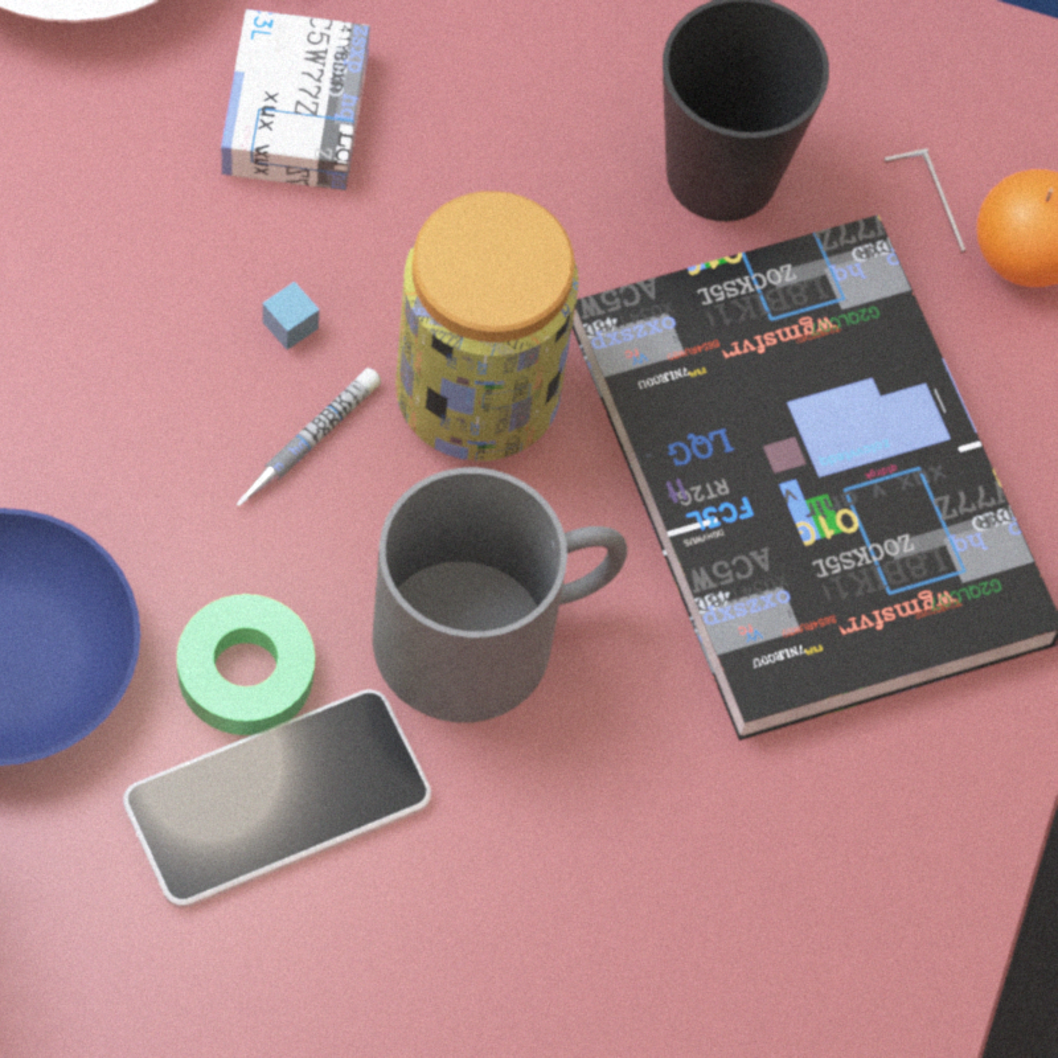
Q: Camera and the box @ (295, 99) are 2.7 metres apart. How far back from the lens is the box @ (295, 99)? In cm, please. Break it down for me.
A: Distance from the camera ~ 270.0 cm (given)
So the depth is 270.0 cm.
